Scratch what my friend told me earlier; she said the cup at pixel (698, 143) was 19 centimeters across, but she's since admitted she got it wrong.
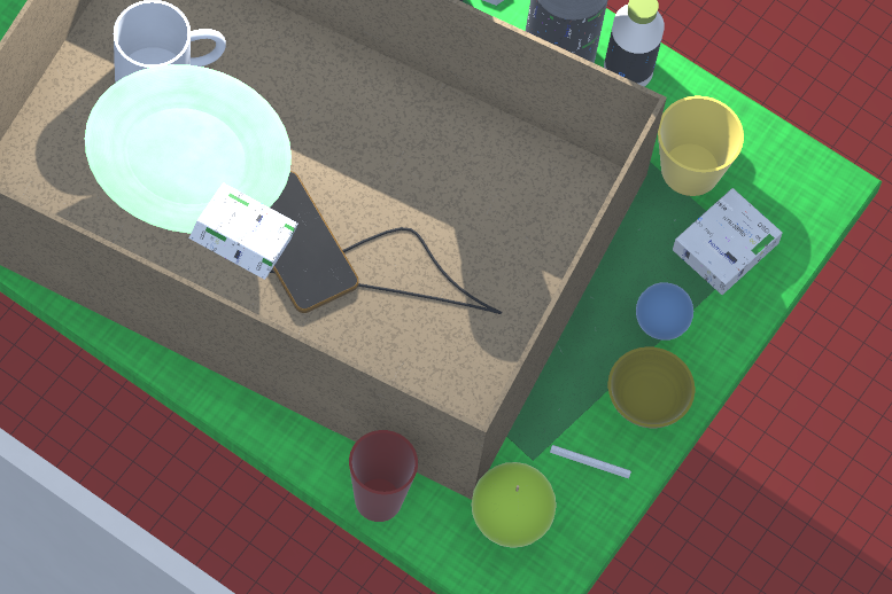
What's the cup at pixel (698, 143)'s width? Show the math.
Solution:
Distance ≈ 352.2 cm
Edge pixels: (659, 146), (742, 146)
Size in the image = 742 − 659 = 83 px
Focal length ≈ 3490 px
Real size = distance × size in the image ÷ focal length = 352.2 × 83 ÷ 3490 = 8.4 cm
